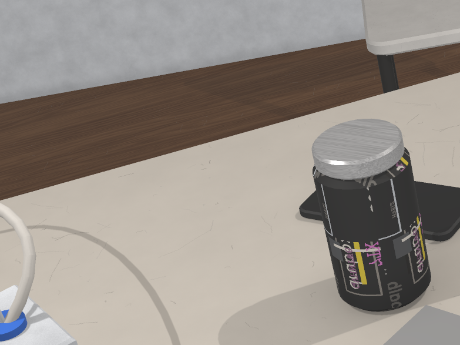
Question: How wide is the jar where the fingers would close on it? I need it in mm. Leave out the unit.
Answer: 69

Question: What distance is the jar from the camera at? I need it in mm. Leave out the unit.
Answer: 938

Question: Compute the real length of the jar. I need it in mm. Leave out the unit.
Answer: 140

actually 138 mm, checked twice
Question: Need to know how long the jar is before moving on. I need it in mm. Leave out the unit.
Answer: 138

